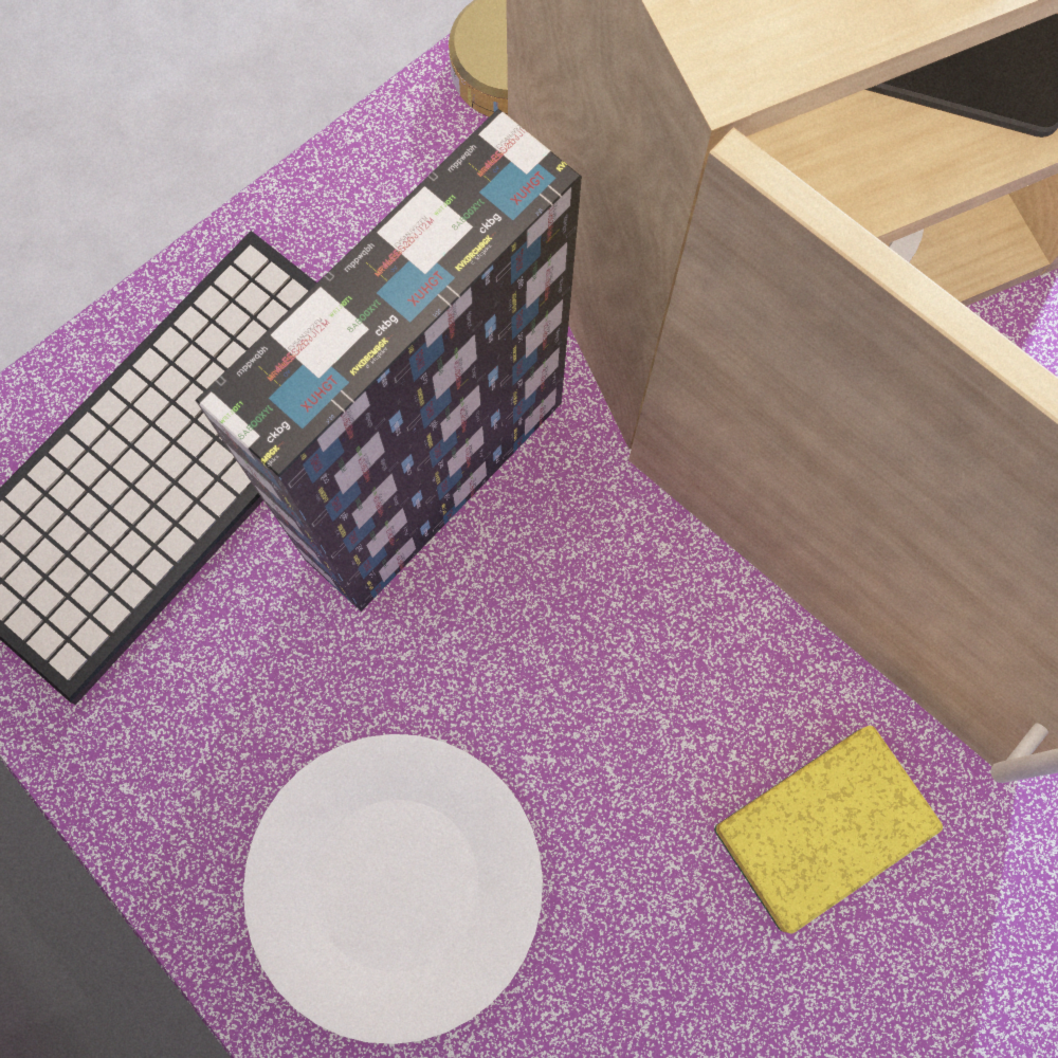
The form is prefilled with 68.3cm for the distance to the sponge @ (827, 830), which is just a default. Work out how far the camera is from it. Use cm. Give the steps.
Real span: about 7.3 cm
Edges: (791, 775), (865, 883)
Span in the image = sqrt((865 - 791)^2 + (883 - 775)^2) = 131 px
Focal length: about 1310 px
Distance = focal length * real span / span in the image = 1310 * 7.3 / 131 = 73.0 cm
